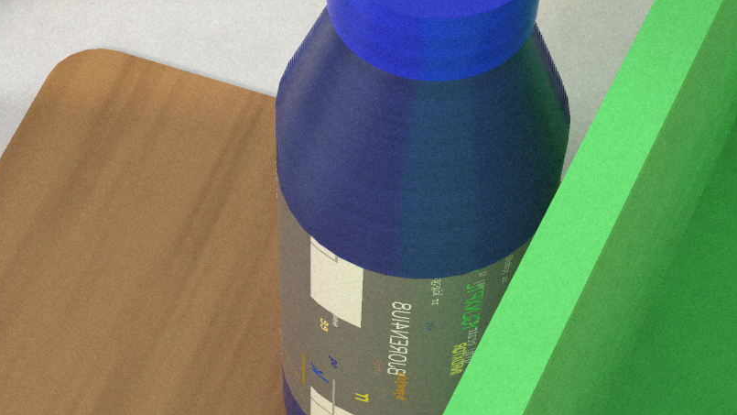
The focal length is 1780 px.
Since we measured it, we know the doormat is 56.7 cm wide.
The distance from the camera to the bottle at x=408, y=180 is 25.6 cm.
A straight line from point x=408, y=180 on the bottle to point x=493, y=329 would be 4.6 cm long.
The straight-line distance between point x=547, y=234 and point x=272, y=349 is 13.6 cm.
